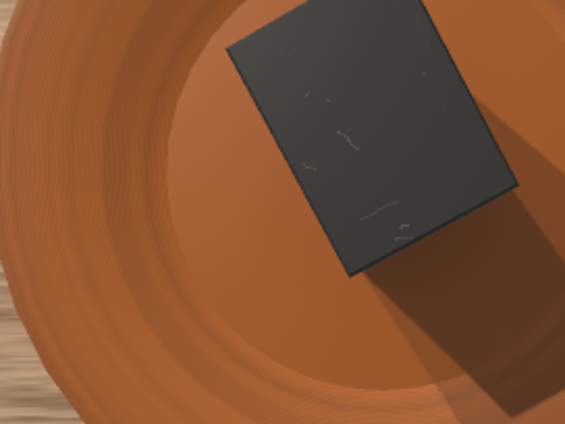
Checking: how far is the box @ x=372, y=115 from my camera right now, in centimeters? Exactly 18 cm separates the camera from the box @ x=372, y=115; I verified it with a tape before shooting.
18
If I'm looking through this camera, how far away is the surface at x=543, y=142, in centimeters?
23.4
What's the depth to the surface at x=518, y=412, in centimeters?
22.4
